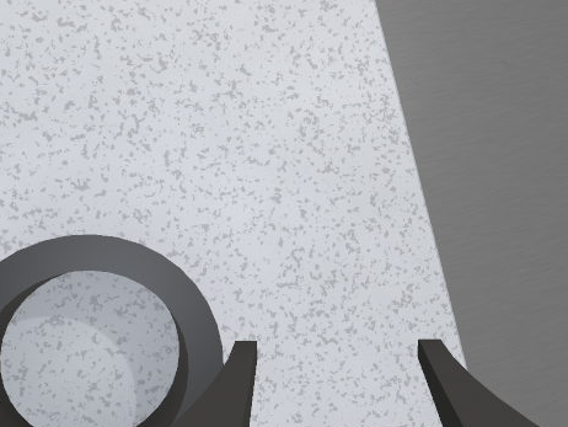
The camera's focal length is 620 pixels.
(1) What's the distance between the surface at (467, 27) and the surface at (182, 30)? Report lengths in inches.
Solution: Approximately 37.9 inches.
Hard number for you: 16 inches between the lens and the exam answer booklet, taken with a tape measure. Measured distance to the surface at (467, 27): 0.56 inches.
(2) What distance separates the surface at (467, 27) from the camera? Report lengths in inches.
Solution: It looks closer to 44.8 inches, so I'd double-check that 0.56 inches.
